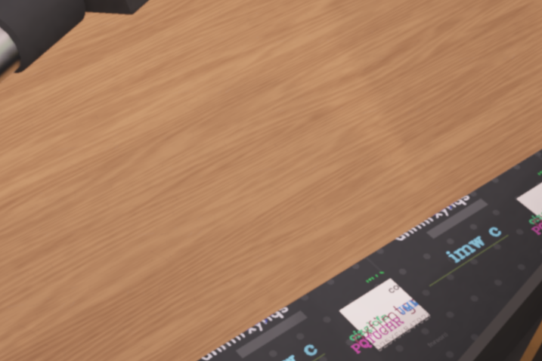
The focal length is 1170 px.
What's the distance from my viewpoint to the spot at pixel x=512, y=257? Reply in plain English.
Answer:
I'd say 37.6 inches.
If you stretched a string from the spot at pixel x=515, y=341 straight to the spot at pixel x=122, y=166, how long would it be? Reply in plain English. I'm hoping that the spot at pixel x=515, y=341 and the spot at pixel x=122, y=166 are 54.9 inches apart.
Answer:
About 54.8 inches.
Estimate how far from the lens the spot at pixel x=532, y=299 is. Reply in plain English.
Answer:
Its depth is about 33.5 inches.
